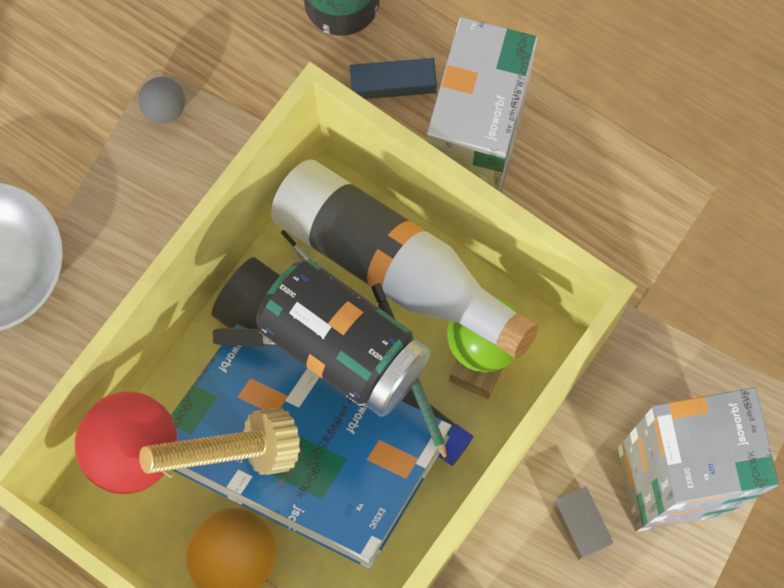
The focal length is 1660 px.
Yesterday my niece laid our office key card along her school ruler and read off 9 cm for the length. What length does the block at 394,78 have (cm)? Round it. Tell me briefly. 7 cm, roughly.
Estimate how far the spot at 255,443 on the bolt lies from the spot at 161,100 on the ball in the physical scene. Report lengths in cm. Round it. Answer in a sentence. My estimate is 34 cm.
